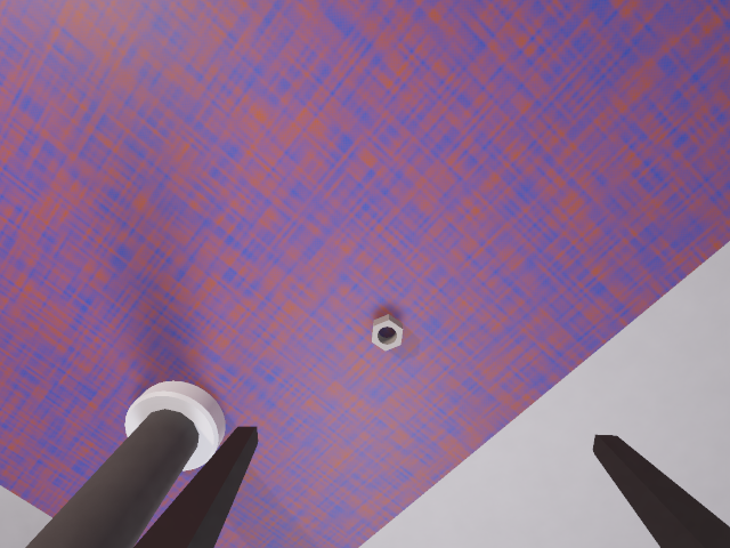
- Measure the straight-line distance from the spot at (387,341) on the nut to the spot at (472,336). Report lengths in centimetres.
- 7.7 centimeters
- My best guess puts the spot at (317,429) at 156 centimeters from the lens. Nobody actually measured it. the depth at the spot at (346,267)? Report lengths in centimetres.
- 32.1 centimeters
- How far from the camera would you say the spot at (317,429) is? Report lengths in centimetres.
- 36.7 centimeters
